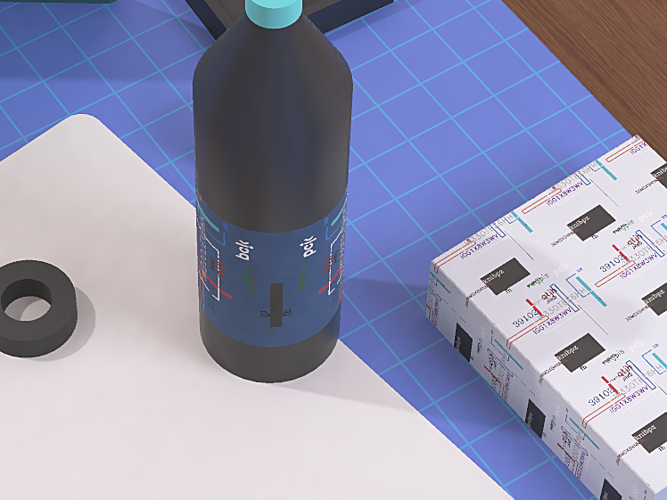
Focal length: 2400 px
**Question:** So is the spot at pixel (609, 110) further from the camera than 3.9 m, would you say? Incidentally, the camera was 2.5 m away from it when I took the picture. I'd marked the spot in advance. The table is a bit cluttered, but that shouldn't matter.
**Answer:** No

